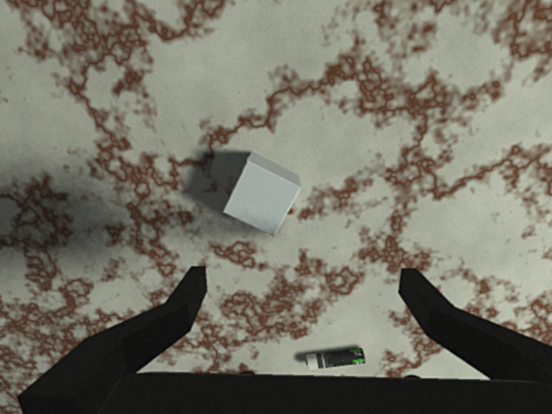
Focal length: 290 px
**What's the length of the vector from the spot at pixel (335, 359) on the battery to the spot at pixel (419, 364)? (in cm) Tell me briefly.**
Straight line: 7.1 centimeters.

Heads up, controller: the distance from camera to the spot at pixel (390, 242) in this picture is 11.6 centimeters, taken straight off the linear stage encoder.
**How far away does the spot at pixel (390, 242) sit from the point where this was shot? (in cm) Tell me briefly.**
It's 11.6 centimeters, as stated.

